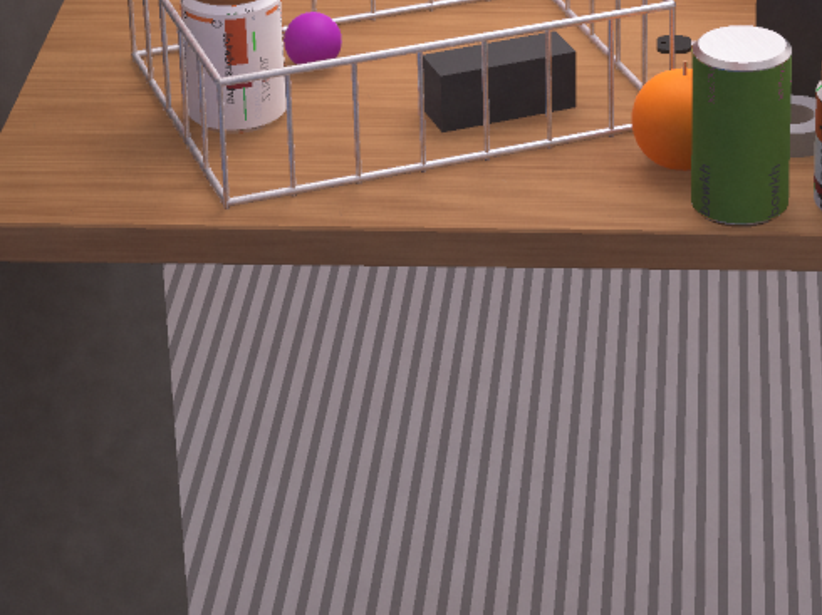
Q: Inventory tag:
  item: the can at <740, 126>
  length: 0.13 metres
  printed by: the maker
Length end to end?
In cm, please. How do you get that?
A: Physical size ≈ 13.0 cm (as stated)
No estimate is needed, so the answer is 13.0 cm.
